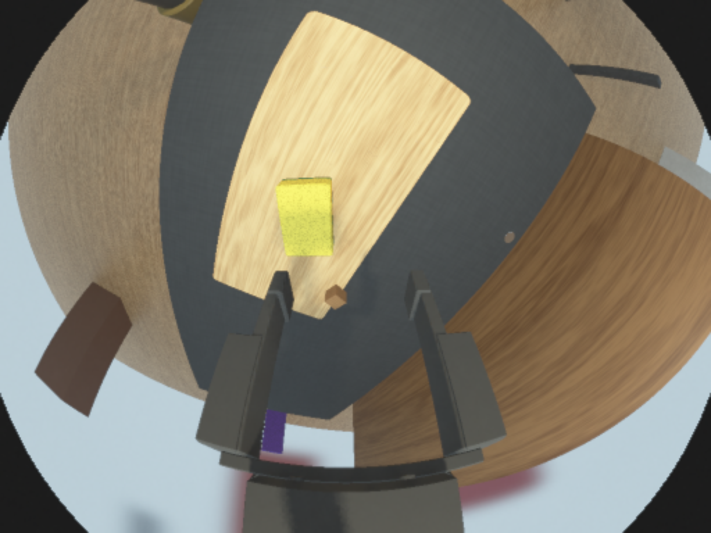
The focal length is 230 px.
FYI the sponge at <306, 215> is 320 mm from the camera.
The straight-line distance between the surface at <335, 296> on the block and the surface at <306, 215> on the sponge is 169 mm.
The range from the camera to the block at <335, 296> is 427 mm.
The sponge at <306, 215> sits 320 mm from the camera.
